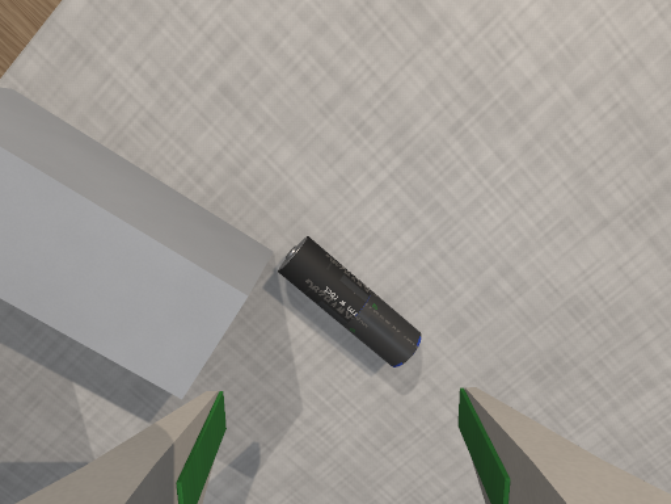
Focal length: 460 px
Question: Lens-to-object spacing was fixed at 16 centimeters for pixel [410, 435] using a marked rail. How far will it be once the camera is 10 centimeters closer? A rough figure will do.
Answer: 6 centimeters.

